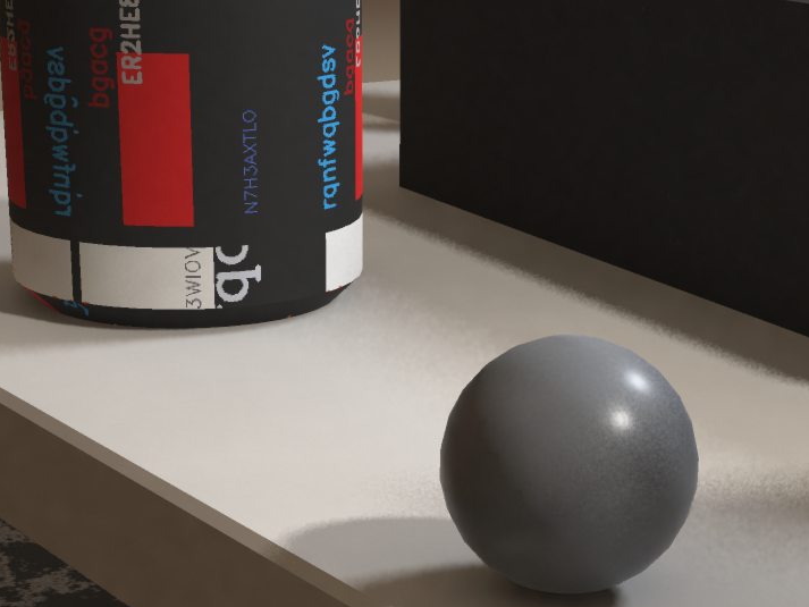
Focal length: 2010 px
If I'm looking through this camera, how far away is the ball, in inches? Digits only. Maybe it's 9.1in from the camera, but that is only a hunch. 11.4
